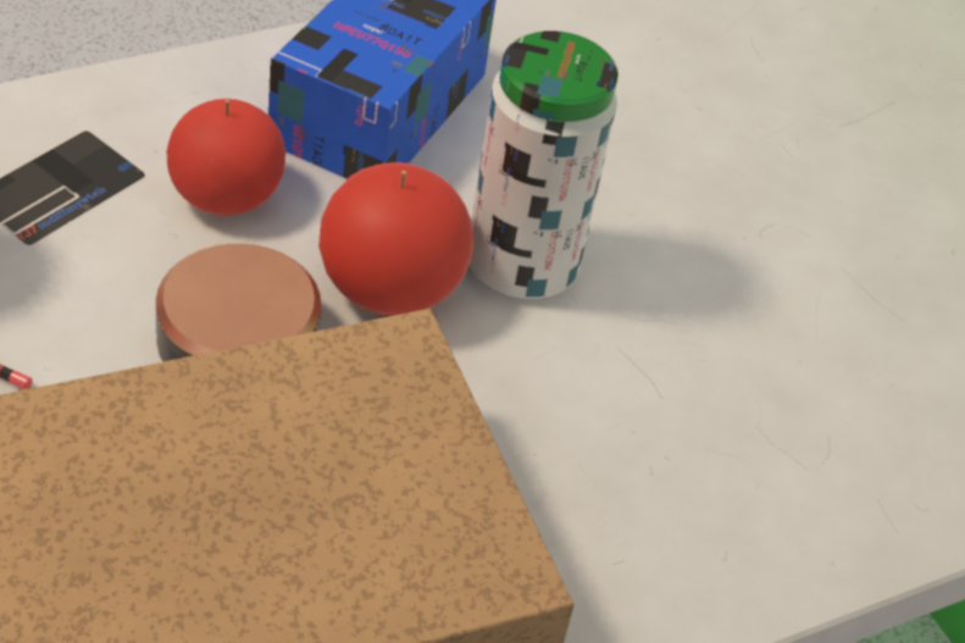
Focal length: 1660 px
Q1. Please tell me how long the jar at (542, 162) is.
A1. 0.149 meters

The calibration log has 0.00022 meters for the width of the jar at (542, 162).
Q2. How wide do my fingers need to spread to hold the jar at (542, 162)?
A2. Roughly 0.061 meters. The 0.00022 meters figure must have the wrong number or unit.

